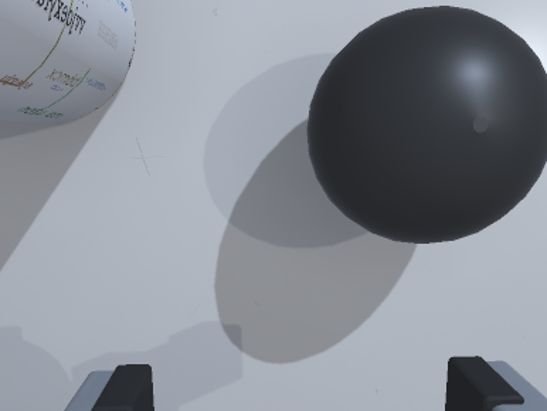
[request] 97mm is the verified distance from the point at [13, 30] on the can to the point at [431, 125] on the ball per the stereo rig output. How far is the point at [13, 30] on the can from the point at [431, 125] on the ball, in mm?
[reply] 97mm
